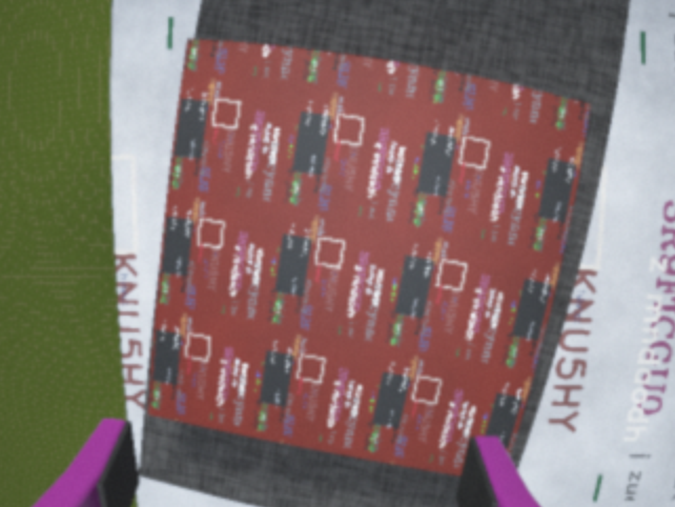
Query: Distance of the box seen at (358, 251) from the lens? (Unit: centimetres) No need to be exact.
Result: 38 cm
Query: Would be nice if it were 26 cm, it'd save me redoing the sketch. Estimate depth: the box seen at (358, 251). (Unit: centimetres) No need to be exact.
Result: 38 cm
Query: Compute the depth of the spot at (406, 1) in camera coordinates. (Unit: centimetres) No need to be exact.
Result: 43 cm
